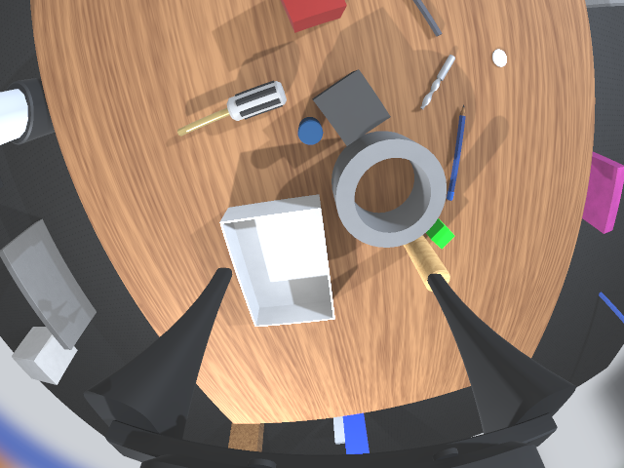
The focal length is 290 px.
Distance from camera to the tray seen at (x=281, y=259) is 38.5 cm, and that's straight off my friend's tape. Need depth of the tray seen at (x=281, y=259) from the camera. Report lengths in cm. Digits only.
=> 38.5
